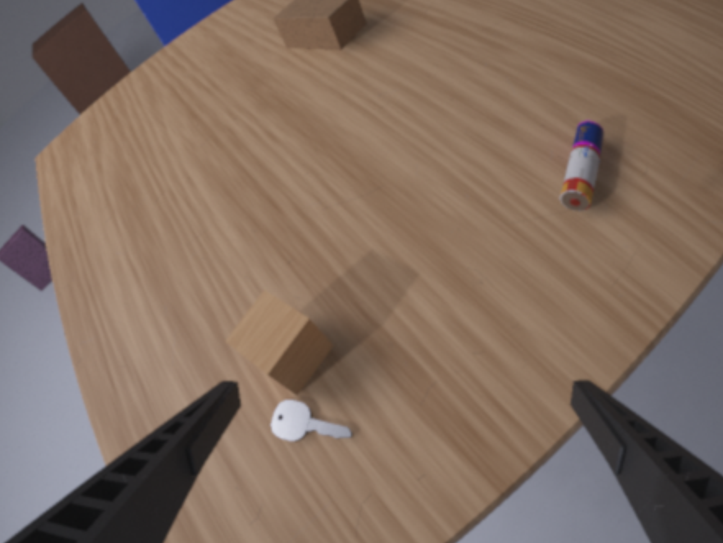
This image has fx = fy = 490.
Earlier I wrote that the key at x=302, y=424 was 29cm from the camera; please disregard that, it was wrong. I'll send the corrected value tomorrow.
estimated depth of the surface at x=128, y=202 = 47cm
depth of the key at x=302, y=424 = 28cm
